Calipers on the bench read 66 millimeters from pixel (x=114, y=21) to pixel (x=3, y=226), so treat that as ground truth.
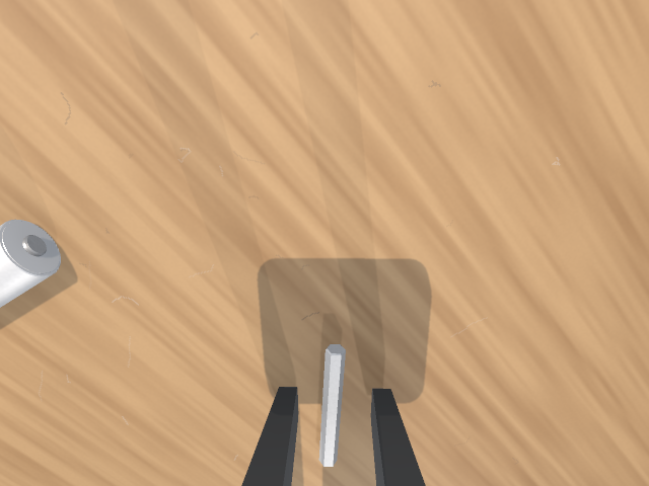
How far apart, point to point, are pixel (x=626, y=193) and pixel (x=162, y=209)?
roughly 148 millimeters
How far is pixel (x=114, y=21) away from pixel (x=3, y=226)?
66 millimeters
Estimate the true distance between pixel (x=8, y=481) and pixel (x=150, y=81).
roughly 178 millimeters
